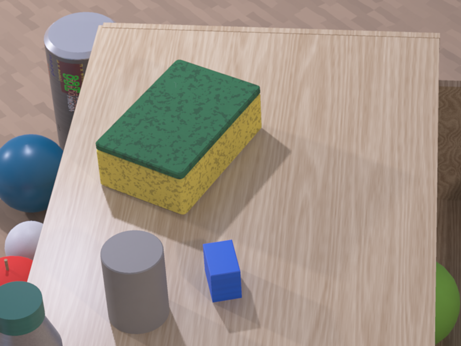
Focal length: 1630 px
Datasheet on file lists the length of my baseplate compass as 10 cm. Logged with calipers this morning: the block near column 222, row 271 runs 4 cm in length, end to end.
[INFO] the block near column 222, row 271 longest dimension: 4 cm
